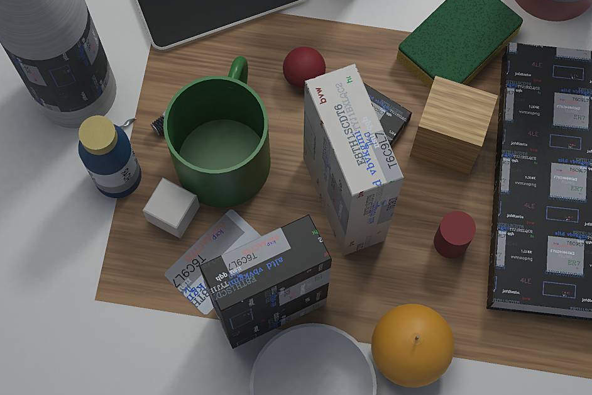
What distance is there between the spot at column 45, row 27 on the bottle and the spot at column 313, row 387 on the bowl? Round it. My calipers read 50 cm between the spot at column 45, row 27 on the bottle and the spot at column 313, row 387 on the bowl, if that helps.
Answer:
50 cm
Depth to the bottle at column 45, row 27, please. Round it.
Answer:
112 cm
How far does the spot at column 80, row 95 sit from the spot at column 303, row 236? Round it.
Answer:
36 cm
